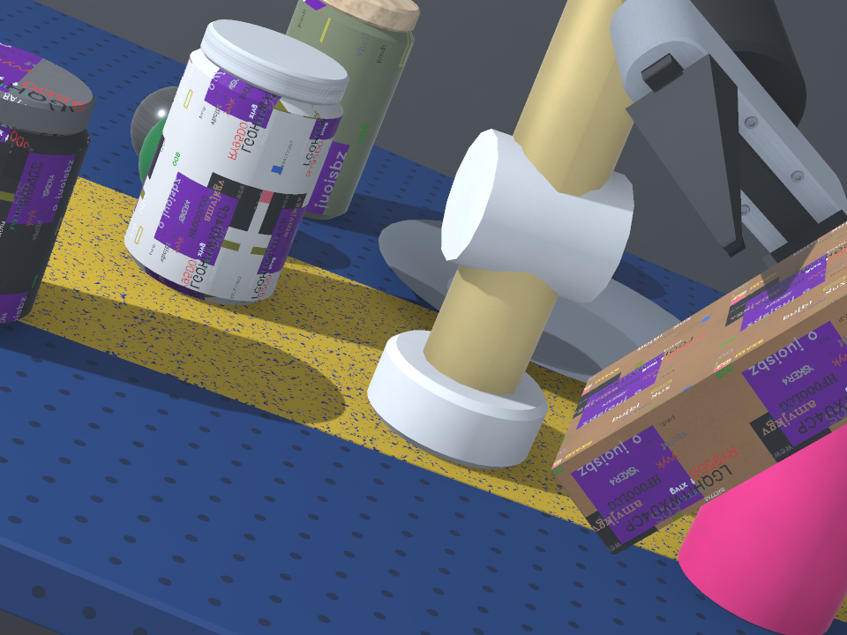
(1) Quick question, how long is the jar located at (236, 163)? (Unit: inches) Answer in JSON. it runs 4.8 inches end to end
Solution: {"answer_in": 4.8}
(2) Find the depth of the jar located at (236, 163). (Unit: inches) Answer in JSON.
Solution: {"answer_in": 31.3}
